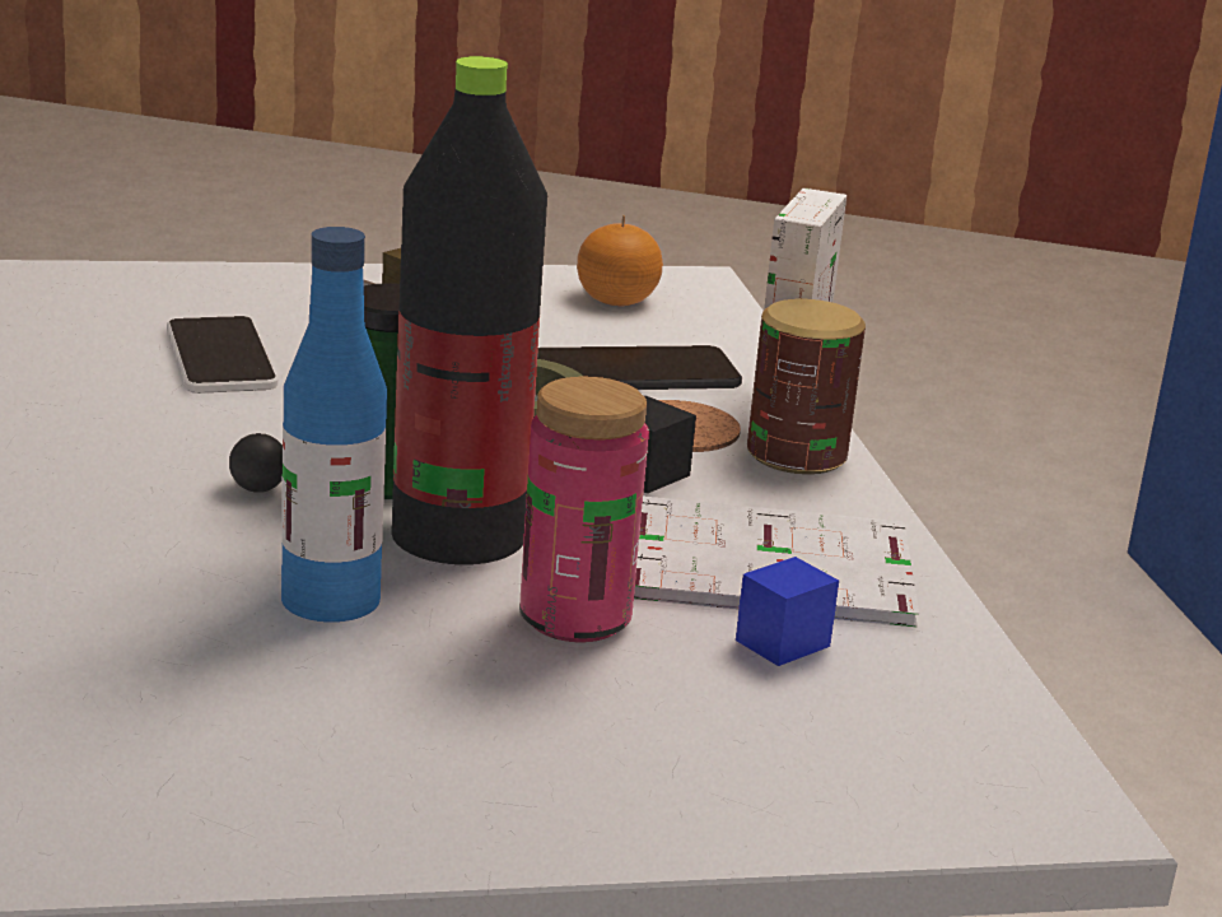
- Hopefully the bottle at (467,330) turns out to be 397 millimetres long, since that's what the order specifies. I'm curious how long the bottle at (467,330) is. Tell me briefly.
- Roughly 316 millimetres.
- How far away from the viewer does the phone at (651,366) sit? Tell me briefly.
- The phone at (651,366) sits about 1571 millimetres away.
